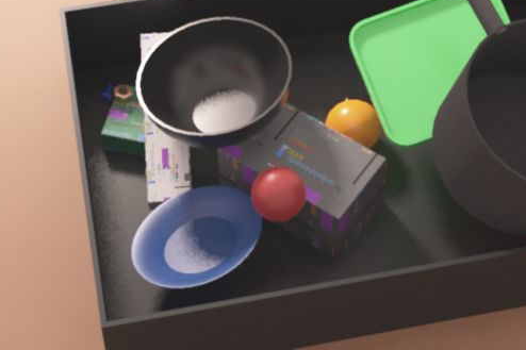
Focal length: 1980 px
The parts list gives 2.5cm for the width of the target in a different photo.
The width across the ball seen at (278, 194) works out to 5cm.
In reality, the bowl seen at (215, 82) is 16cm wide.
